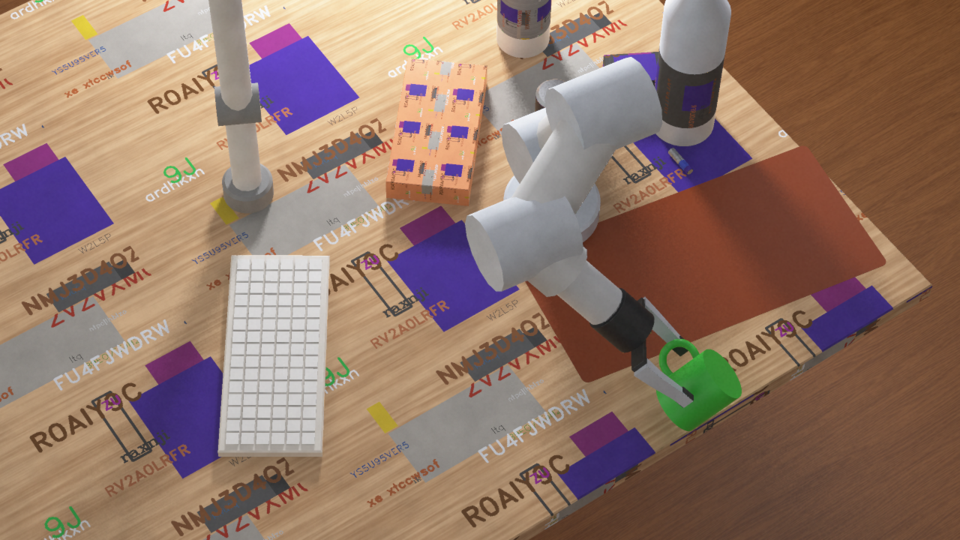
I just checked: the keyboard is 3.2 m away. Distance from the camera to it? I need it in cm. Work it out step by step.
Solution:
Distance = 320.0 cm (as stated)
No estimate is needed, so the answer is 320.0 cm.
